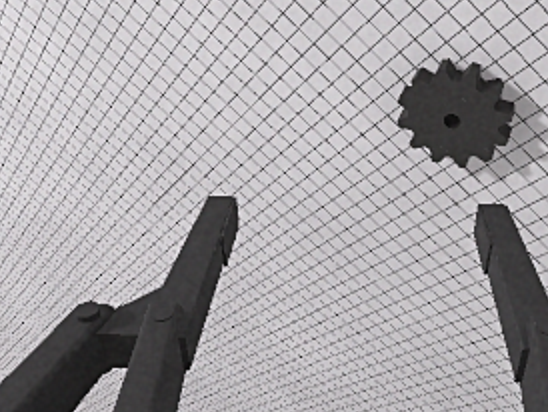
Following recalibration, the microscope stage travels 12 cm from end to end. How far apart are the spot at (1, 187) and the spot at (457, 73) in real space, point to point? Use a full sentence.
Measured point to point, the spot at (1, 187) and the spot at (457, 73) are 30.7 cm apart.
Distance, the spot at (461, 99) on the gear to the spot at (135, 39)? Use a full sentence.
Measured in 3D, the distance from the spot at (461, 99) on the gear to the spot at (135, 39) is 14.4 cm.
